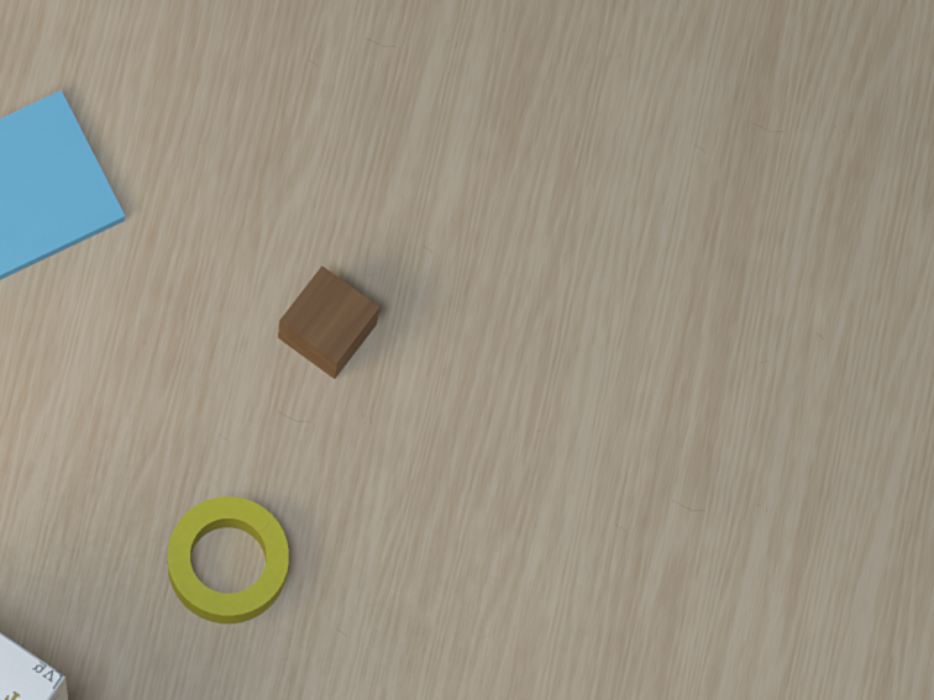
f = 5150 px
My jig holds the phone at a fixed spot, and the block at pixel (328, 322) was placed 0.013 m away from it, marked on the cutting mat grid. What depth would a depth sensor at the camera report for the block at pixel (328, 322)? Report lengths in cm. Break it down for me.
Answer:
0.013 m can't be right, so I'll go by the picture.
Physical size ≈ 3.3 cm
Edges: (297, 299), (360, 346)
Size in pixels = √((360 - 297)² + (346 - 299)²) = 79 px
Depth = focal length × physical size / size in pixels = 5150 × 3.3 / 79 = 215.1 cm
